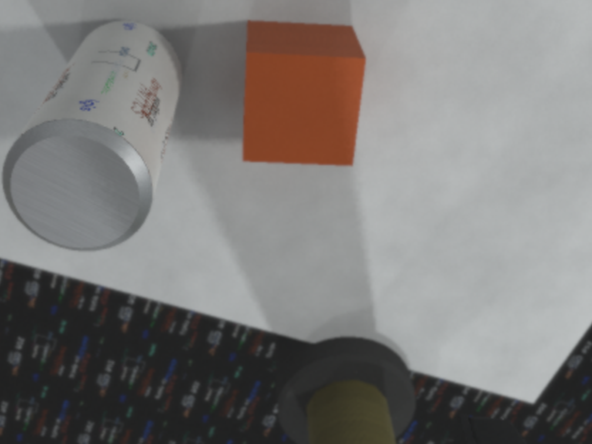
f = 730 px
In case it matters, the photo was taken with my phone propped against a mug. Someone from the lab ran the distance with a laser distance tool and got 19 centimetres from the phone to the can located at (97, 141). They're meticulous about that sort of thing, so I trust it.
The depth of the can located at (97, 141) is 19 centimetres.
